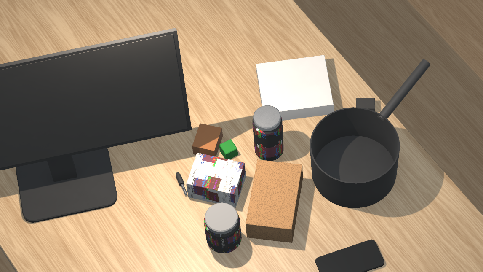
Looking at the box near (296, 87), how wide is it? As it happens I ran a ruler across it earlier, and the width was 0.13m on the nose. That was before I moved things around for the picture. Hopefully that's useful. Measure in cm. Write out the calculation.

Actual size = 13.0 cm (your figure)
There's nothing to calculate: the width is 13.0 cm.
